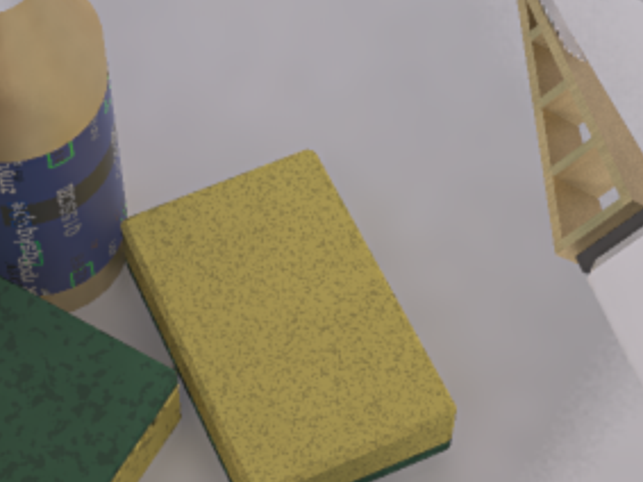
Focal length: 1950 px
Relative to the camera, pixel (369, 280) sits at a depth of 61.7 cm.
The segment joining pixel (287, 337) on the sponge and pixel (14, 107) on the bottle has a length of 12 cm.
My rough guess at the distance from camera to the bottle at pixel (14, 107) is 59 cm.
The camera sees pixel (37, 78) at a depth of 53.9 cm.
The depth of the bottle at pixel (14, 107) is 54.1 cm.
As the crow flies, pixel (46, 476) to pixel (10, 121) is 10.9 cm.
